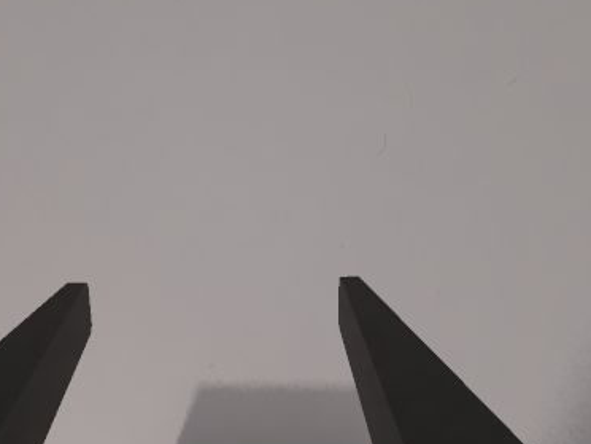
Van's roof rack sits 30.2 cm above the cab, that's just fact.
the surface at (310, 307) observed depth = 26.9 cm
